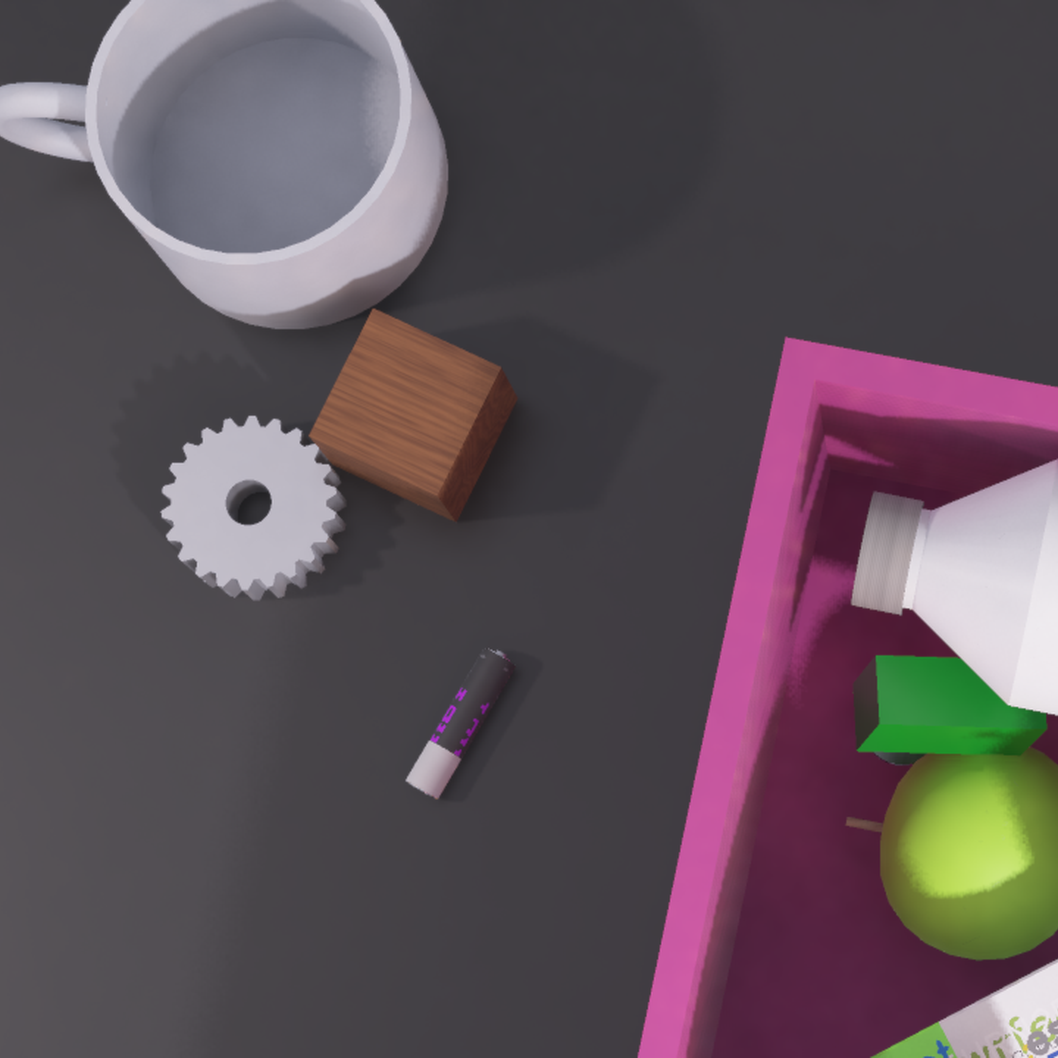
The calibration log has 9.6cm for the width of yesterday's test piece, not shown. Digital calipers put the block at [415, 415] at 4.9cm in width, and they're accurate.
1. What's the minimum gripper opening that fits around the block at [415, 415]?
4.9cm
